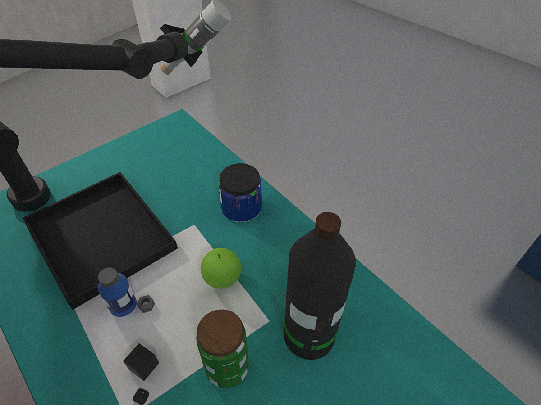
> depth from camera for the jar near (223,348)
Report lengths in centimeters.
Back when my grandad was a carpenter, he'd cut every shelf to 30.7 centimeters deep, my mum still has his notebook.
I'd say 57.8 centimeters.
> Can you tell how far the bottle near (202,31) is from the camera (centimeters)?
The bottle near (202,31) sits about 103.6 centimeters away.
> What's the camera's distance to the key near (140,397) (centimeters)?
The camera is 66.6 centimeters from the key near (140,397).
